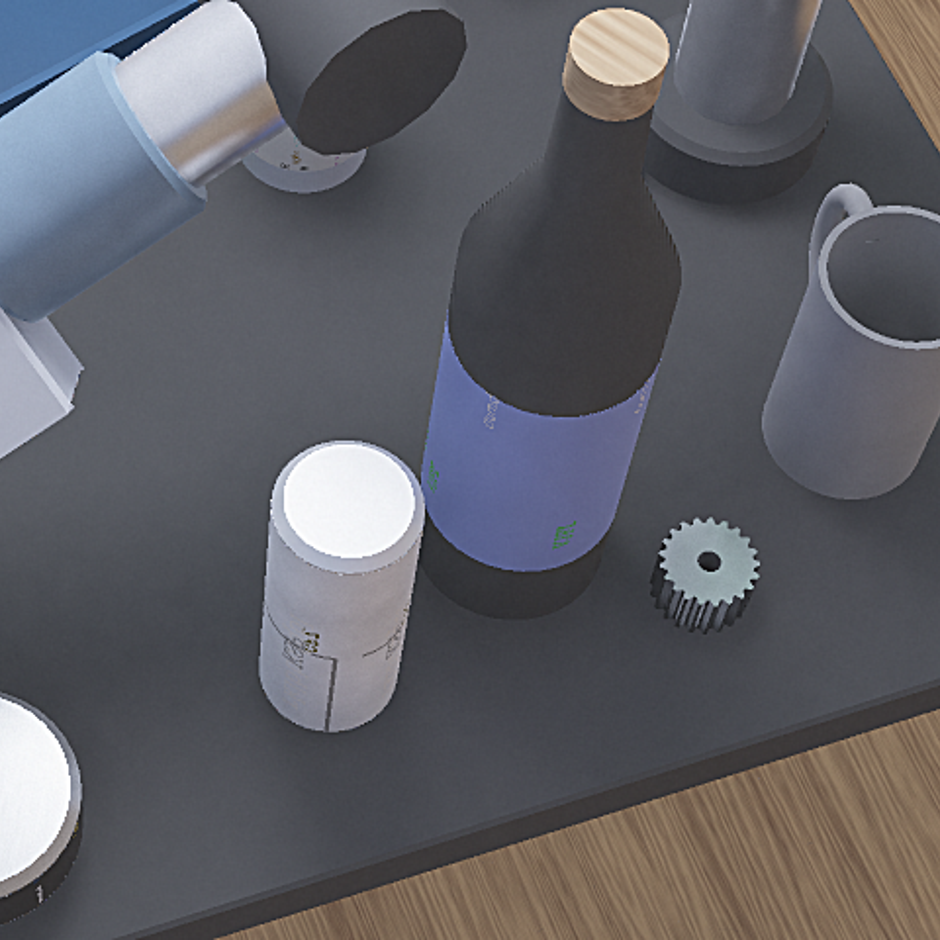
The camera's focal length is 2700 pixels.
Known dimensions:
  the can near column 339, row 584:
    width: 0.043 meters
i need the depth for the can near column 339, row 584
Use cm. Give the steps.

Actual size ≈ 4.3 cm (from the question)
Opposite edges: (267, 581), (409, 591)
Size in pixels = √((409 − 267)² + (591 − 581)²) = 142 px
Depth = focal length × actual size ÷ size in pixels = 2700 × 4.3 ÷ 142 = 81.8 cm
